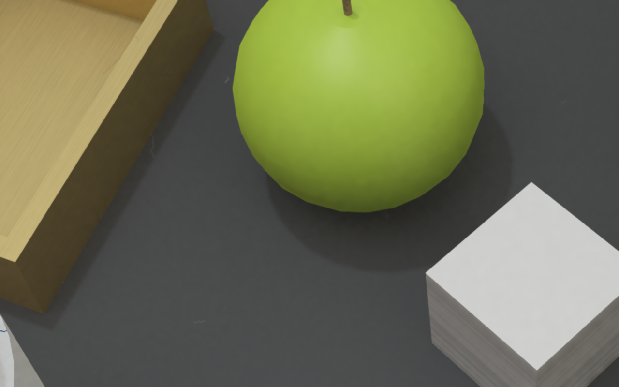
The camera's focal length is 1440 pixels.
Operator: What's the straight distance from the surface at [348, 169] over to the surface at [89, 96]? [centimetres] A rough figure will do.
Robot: 13 centimetres
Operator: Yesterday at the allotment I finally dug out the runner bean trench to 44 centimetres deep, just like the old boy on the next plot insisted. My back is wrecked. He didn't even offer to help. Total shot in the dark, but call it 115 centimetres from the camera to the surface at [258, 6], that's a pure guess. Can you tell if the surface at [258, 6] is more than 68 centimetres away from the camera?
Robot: No
